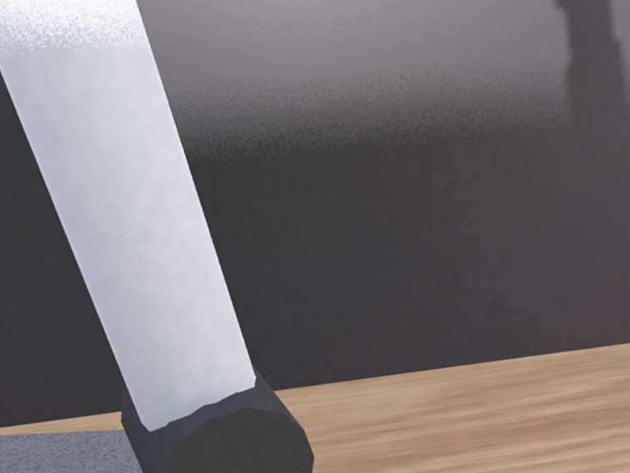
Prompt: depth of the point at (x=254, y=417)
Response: Around 408 millimetres.

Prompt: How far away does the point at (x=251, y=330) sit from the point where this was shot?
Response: Roughly 1077 millimetres.

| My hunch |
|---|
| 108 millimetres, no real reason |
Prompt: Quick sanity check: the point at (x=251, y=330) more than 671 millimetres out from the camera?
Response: Yes

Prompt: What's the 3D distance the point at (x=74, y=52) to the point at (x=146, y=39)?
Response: It comes to 39 millimetres.

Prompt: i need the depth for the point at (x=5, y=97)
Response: It's about 949 millimetres away.

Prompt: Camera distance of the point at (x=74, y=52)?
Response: Roughly 344 millimetres.

